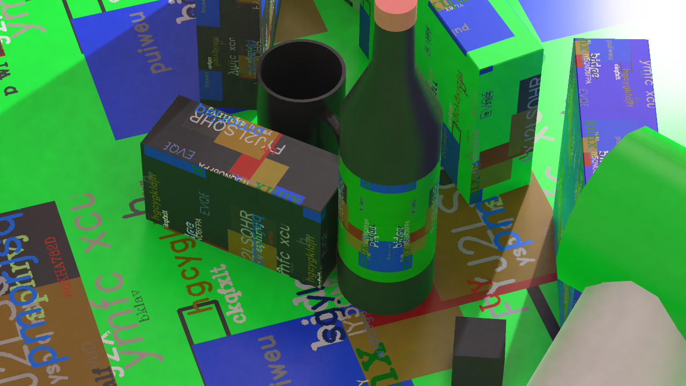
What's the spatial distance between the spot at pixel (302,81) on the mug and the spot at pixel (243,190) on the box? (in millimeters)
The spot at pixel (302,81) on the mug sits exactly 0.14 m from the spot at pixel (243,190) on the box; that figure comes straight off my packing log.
I get 140 mm.
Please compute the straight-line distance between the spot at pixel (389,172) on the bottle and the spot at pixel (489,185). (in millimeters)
Straight line: 193 mm.
